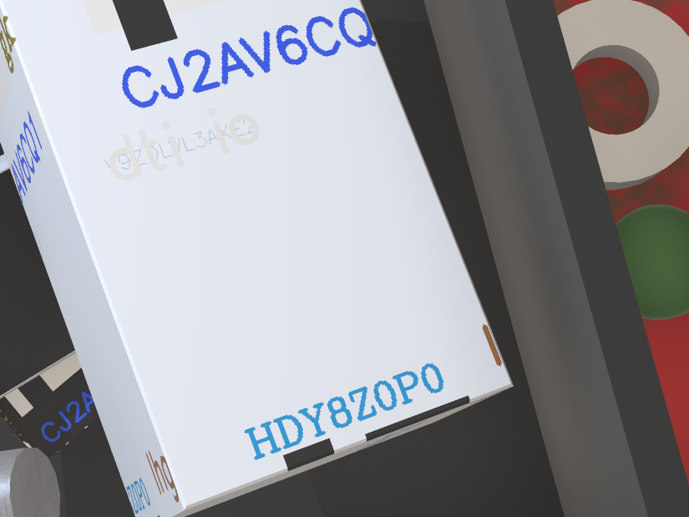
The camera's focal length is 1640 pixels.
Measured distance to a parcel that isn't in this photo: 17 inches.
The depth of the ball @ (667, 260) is 21 inches.
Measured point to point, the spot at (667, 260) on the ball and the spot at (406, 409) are 6 inches apart.
